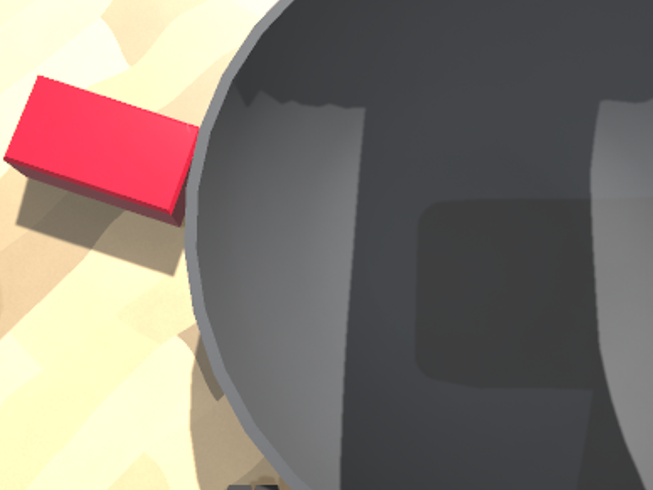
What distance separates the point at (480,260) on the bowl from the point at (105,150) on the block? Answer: 4.9in.
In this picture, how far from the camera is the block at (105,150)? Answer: 7.2in.
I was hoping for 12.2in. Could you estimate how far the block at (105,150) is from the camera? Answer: 7.2in.
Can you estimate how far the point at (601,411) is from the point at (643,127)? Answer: 3.6in.
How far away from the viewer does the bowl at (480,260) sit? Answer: 8in.
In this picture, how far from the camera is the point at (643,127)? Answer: 7.9in.
